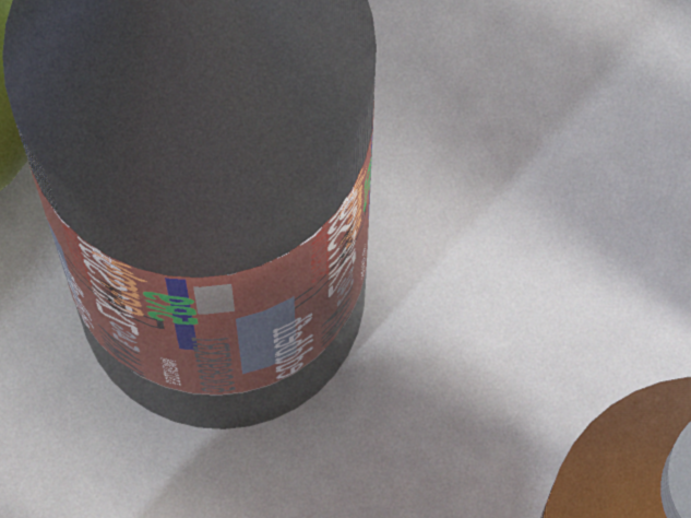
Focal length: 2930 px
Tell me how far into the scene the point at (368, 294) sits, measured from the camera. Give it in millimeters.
773 millimetres.

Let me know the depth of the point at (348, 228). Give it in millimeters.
650 millimetres.

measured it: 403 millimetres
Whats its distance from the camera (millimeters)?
403 millimetres.

